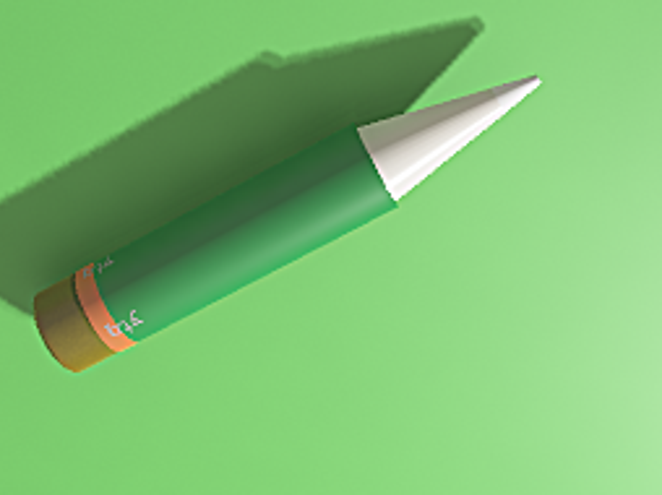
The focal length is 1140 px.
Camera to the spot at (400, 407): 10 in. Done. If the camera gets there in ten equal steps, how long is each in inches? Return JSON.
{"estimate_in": 1}
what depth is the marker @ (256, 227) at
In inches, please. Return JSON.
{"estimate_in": 8.4}
